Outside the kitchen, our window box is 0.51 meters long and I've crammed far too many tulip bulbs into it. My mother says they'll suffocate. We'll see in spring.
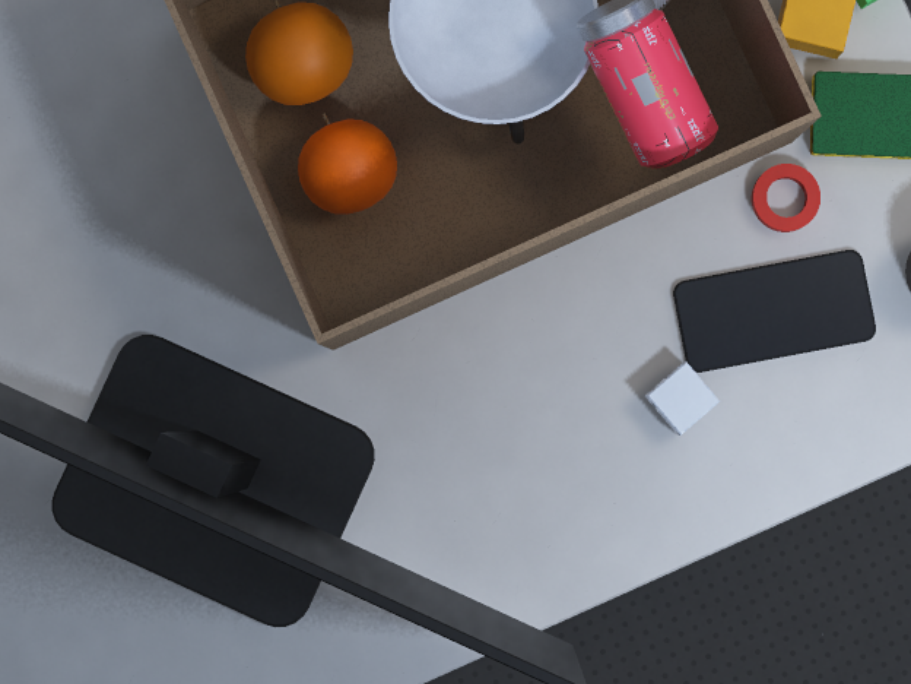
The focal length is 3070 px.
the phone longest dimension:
0.15 meters
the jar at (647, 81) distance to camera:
2.24 meters
